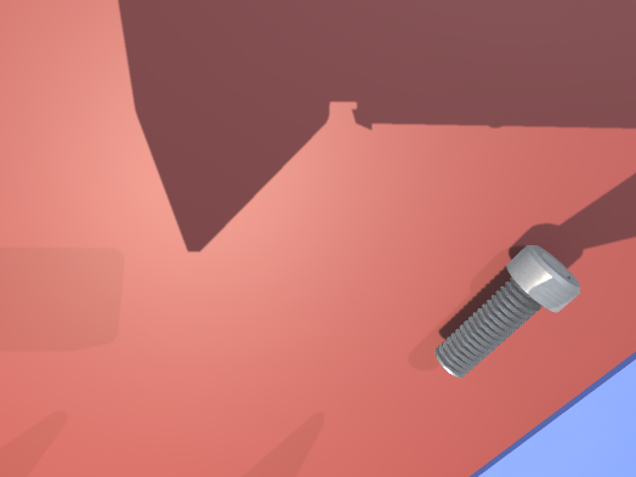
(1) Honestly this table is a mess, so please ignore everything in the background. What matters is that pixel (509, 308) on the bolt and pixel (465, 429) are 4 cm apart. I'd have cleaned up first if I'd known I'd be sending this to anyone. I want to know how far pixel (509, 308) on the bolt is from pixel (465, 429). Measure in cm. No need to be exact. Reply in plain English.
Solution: No need to estimate: it's 4 cm.
